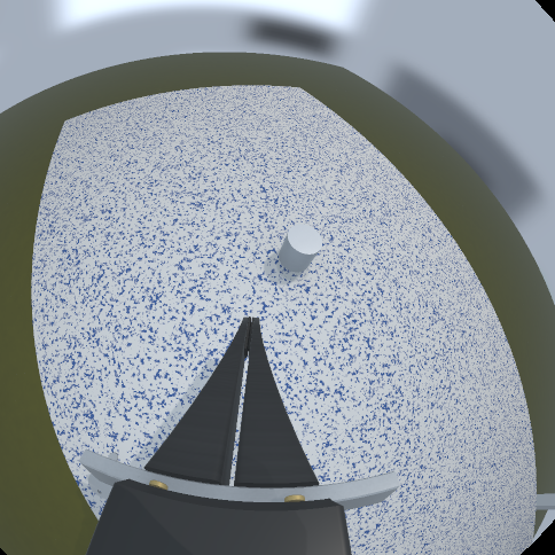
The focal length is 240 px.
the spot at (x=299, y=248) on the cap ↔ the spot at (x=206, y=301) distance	9 cm
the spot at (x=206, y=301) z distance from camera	19 cm
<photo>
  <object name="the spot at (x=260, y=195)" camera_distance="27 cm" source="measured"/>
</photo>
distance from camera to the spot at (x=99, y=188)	22 cm
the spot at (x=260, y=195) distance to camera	27 cm
